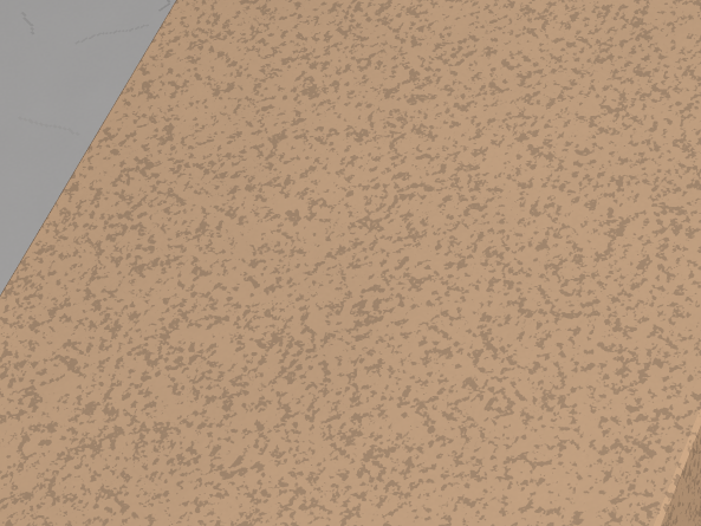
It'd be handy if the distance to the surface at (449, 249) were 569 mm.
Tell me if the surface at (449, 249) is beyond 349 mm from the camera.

yes

